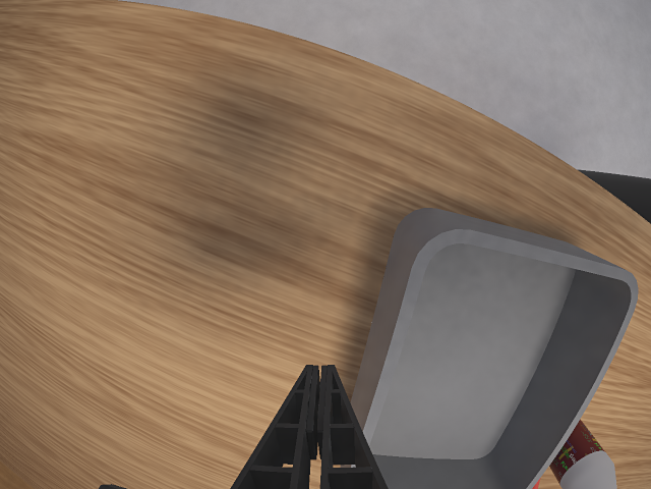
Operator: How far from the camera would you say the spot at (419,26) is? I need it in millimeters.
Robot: That's 770 millimetres.
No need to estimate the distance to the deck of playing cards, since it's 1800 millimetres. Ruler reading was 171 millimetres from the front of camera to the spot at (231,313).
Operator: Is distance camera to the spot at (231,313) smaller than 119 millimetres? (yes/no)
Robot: No
